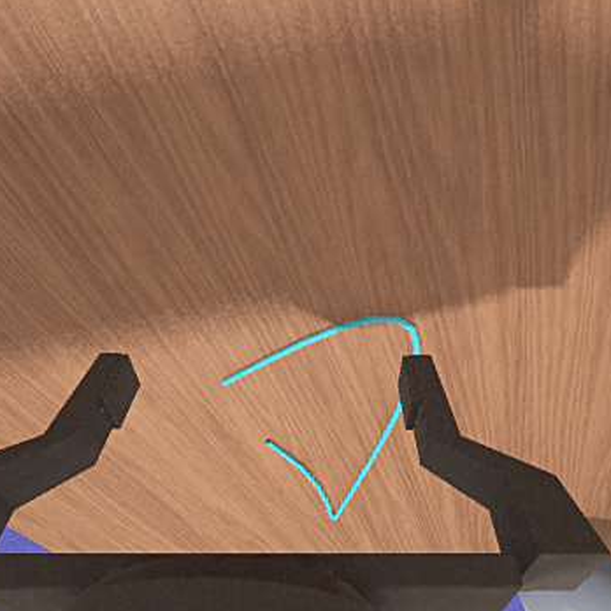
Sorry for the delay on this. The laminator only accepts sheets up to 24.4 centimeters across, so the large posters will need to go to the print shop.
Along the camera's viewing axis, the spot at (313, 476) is 26.1 centimeters out.
